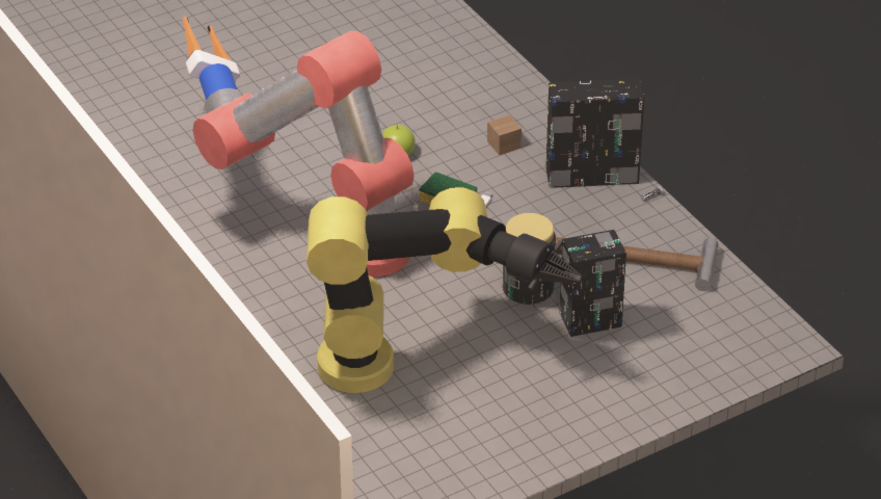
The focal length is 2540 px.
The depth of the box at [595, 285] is 4.17 metres.
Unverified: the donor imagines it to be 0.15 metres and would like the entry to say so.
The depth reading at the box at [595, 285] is 4.17 metres.
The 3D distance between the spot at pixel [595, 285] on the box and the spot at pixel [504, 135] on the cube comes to 0.5 metres.
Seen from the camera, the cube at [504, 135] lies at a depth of 4.58 metres.
